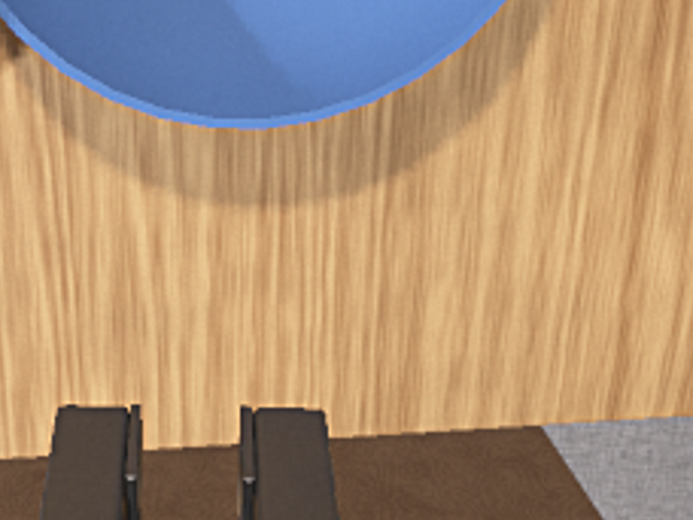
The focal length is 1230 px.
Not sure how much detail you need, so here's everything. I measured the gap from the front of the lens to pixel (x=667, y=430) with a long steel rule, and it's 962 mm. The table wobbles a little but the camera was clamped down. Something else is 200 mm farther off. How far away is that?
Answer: 1162 mm
